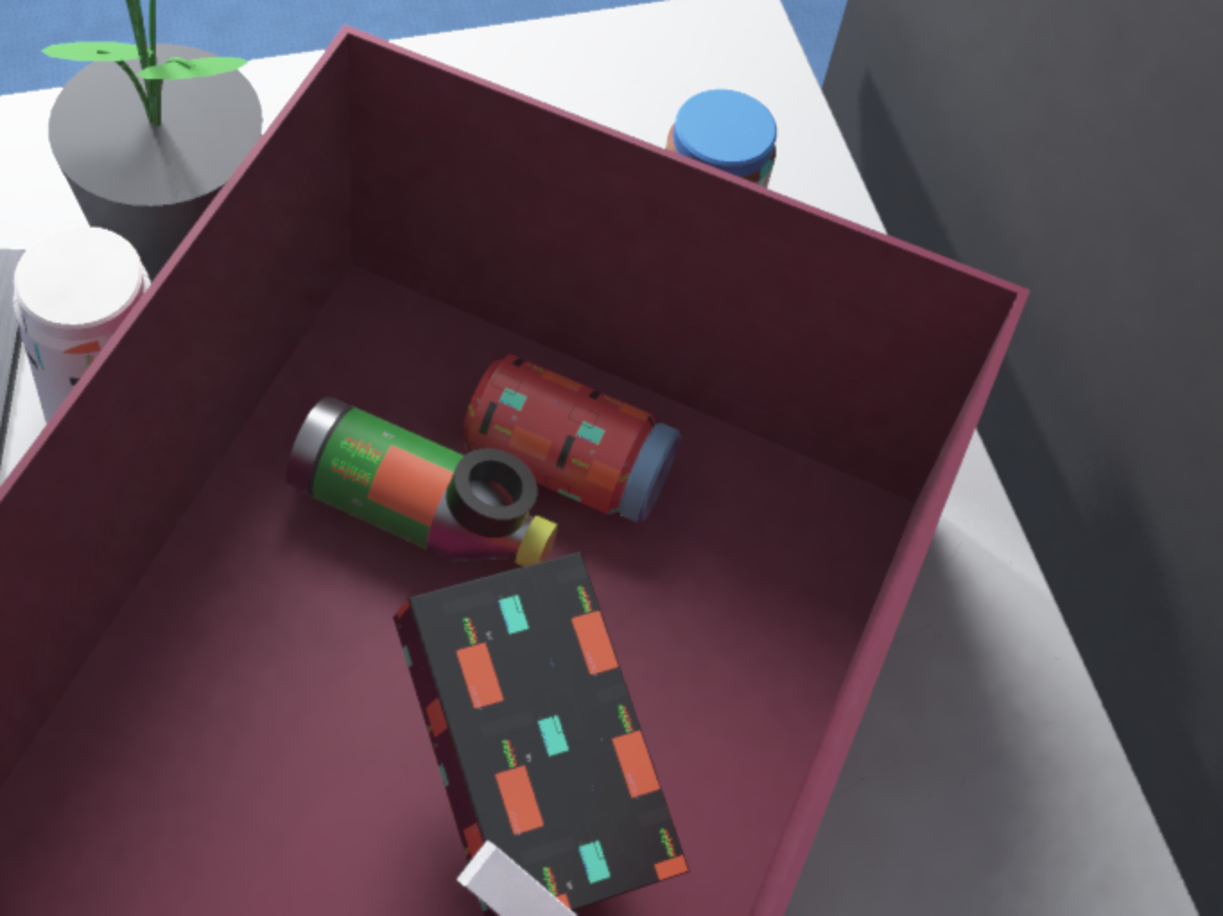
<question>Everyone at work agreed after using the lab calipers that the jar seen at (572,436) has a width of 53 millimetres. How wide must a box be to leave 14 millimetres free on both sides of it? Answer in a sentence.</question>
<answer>That would be 81 millimetres.</answer>
